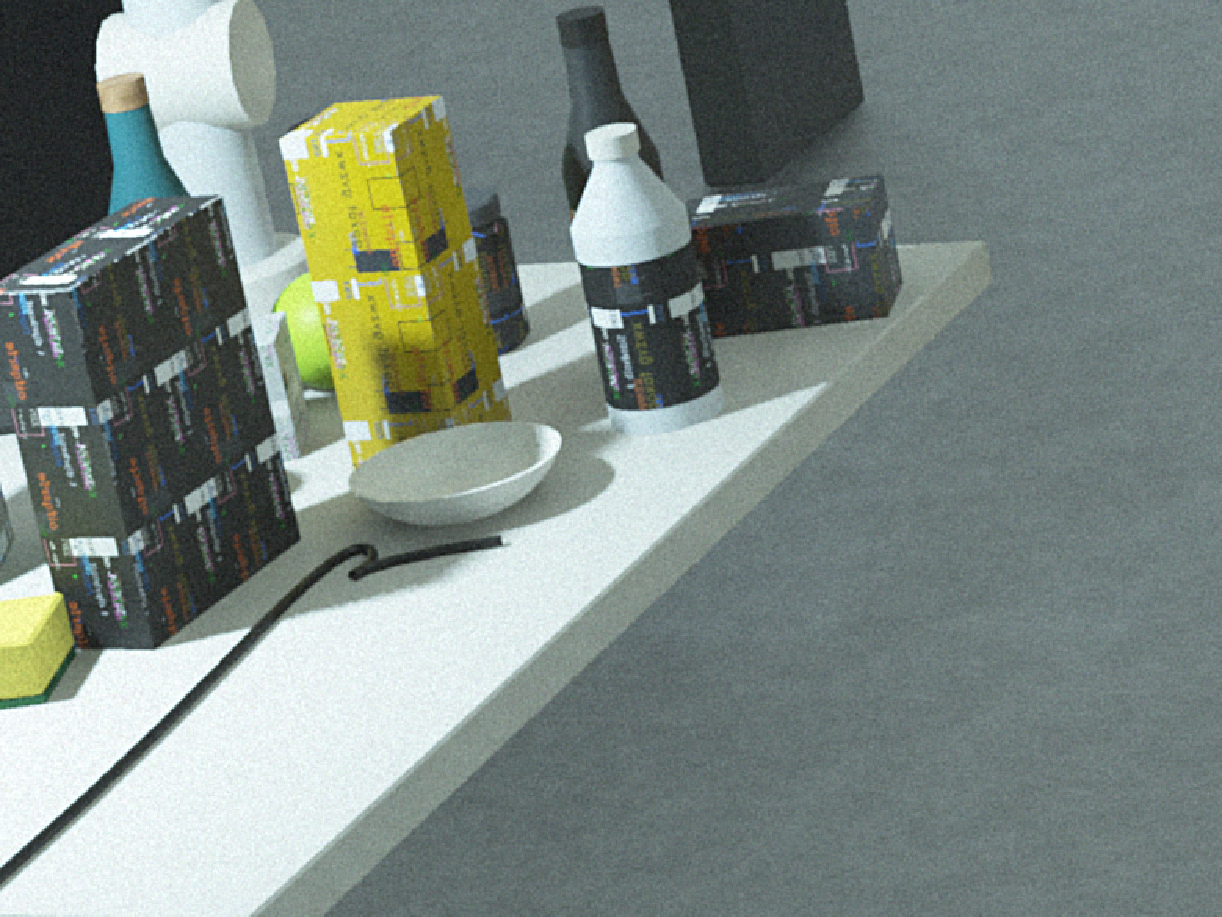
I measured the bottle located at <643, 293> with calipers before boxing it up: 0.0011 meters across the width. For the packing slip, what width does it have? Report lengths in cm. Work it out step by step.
0.0011 meters can't be right, so I'll go by the picture.
Depth: about 275.3 cm
Edges: (583, 290), (696, 267)
Span in pixels = sqrt((696 - 583)^2 + (290 - 267)^2) = 115 px
Focal length: about 4700 px
True span = depth * span in pixels / focal length = 275.3 * 115 / 4700 = 6.7 cm
